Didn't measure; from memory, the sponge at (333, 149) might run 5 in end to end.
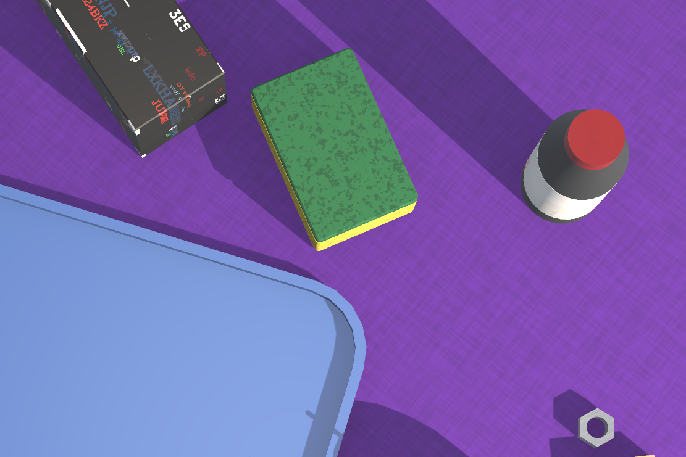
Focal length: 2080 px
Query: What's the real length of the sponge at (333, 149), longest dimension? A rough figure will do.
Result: around 4 in
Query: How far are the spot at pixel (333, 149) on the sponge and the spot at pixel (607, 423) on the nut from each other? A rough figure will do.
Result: around 9 in
